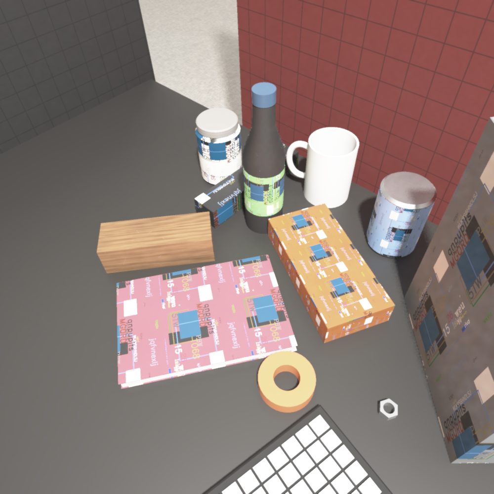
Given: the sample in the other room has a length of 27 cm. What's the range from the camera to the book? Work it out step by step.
True span ≈ 22.1 cm
Opposite edges: (118, 336), (282, 300)
Span in the image = √((282 − 118)² + (336 − 300)²) = 168 px
Focal length ≈ 410 px
Distance from the camera = focal length × true span / span in the image = 410 × 22.1 / 168 = 53.9 cm
